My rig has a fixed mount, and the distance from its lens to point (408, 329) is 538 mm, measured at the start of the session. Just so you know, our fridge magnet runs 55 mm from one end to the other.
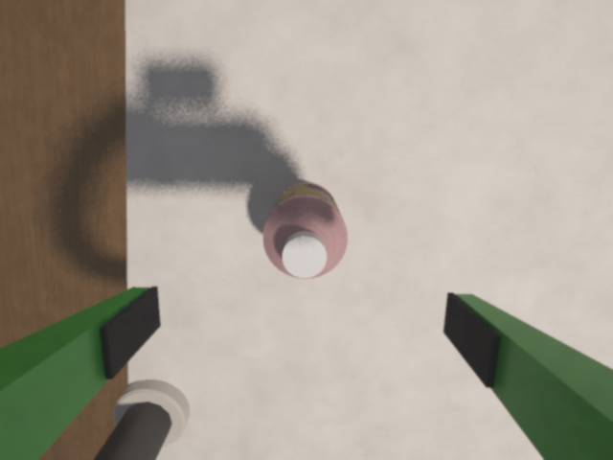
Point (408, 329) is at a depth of 538 mm.
